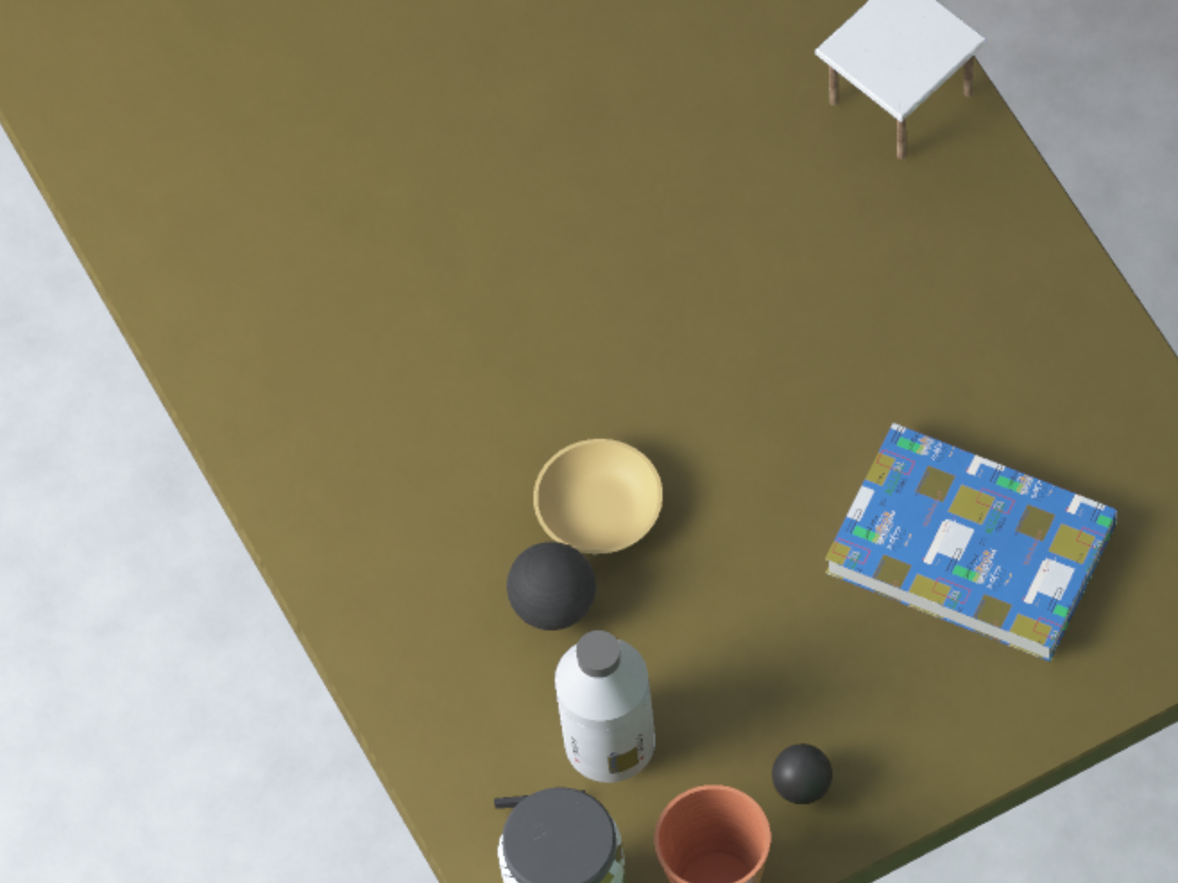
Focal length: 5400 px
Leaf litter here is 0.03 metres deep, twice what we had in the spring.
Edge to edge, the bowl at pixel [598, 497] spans 0.09 metres.
